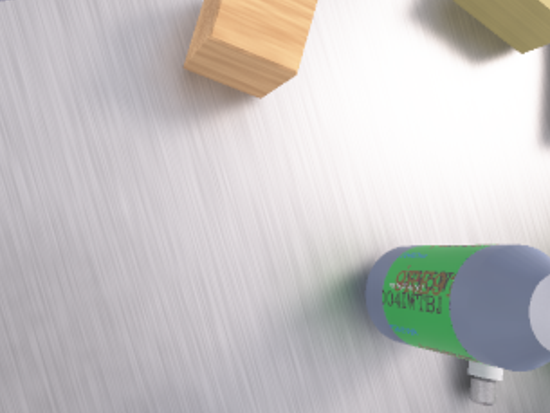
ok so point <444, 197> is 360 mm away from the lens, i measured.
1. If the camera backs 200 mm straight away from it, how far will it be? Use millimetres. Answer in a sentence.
That comes to 560 mm.
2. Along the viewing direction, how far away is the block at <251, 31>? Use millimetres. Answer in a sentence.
The depth is 267 mm.
